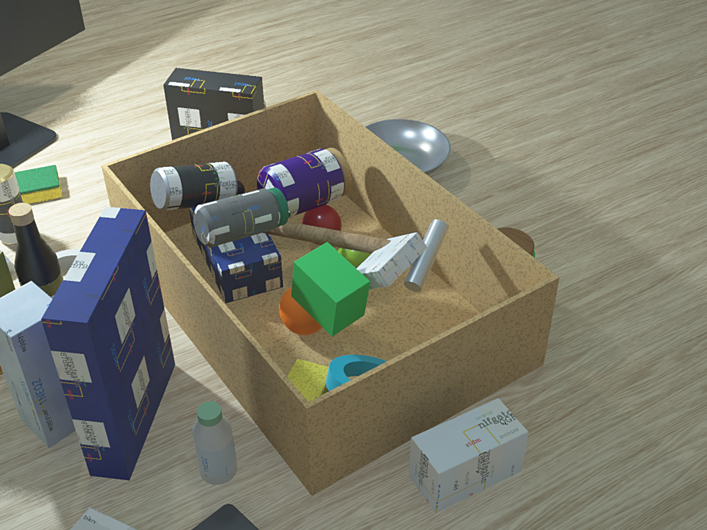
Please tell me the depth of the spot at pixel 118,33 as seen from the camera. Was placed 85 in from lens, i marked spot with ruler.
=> 85 in
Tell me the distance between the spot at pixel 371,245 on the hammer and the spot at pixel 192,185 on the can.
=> around 11.6 in
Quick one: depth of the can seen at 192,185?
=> around 56.3 in
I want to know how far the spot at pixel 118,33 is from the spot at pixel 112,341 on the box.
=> around 49.3 in
